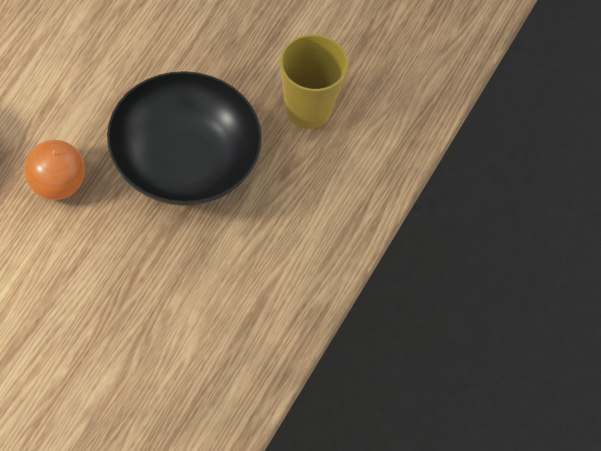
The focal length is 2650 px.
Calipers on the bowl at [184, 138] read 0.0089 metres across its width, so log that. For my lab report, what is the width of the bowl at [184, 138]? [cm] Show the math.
0.0089 metres can't be right, so I'll go by the picture.
Depth ≈ 341.9 cm
Edge pixels: (107, 138), (261, 138)
Size in the image = 261 - 107 = 154 px
Physical size = depth · size in the image / focal length = 341.9 · 154 / 2650 = 19.9 cm
